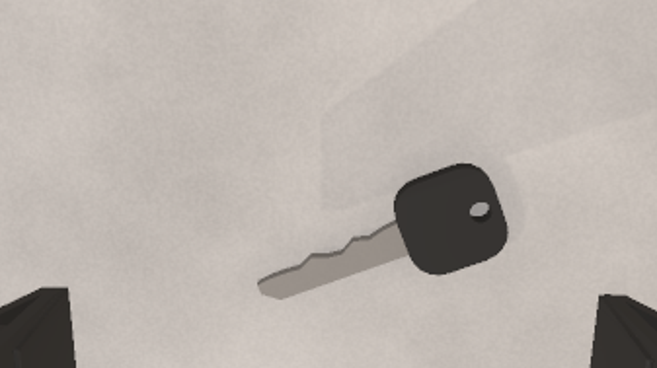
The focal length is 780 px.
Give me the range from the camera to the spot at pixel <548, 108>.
14 cm
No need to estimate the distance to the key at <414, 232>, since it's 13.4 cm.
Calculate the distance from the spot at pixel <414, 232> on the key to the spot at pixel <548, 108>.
3.1 cm
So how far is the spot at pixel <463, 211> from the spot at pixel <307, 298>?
3.3 cm
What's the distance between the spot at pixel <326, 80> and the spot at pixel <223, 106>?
1.8 cm
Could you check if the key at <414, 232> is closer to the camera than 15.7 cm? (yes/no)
Yes
